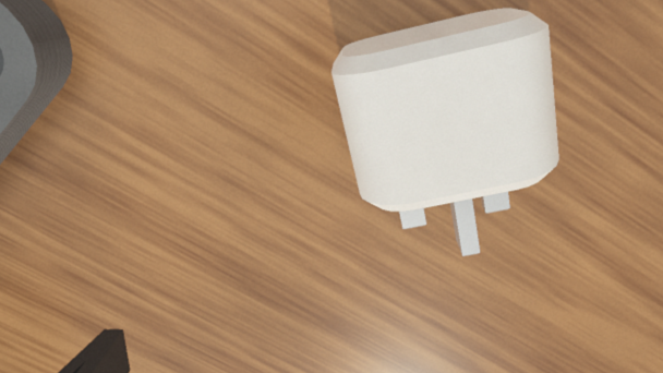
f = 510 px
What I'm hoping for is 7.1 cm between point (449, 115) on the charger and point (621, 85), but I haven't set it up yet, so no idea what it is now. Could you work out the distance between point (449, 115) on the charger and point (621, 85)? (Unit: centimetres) 6.1 cm
